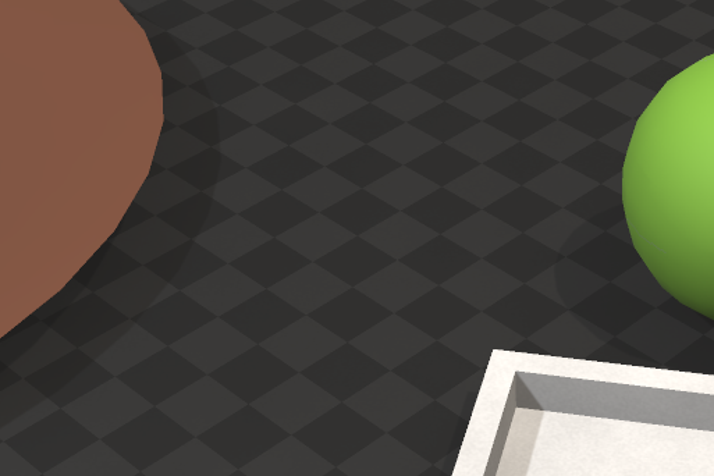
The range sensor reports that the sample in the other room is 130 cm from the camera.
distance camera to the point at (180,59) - 47.6 cm
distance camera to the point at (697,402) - 34.1 cm
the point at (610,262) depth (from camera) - 39.5 cm
